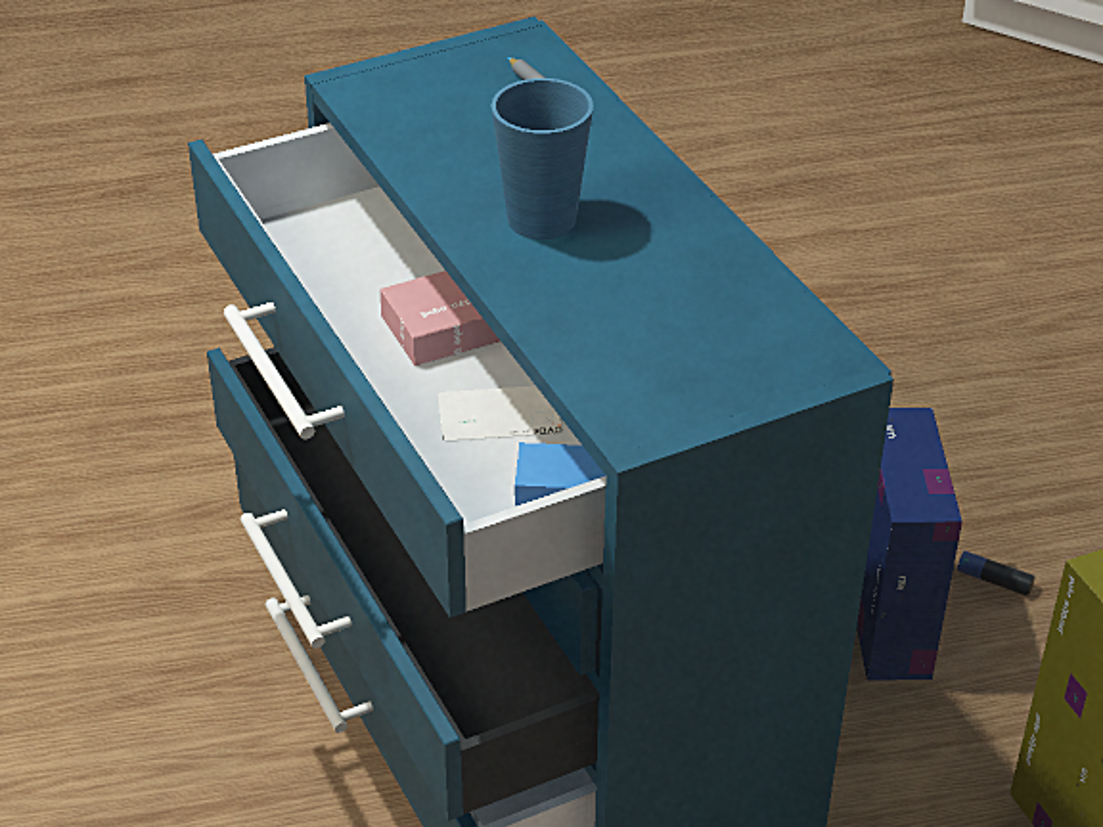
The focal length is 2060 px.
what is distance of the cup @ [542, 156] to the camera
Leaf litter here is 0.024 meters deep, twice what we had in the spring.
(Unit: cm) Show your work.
True span: about 11.2 cm
Endpoints: (542, 79), (542, 238)
Span in pixels = 238 - 79 = 159 px
Depth = focal length * true span / span in pixels = 2060 * 11.2 / 159 = 145.1 cm
